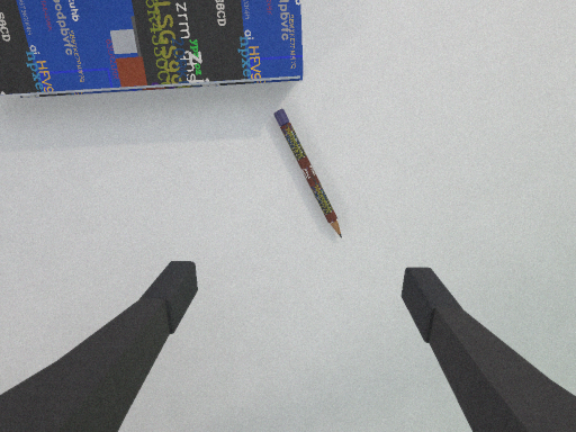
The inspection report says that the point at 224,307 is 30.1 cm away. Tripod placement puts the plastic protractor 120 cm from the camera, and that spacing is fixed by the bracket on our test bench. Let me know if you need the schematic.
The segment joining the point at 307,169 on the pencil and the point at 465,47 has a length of 14.2 cm.
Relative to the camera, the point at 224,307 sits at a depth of 30.1 cm.
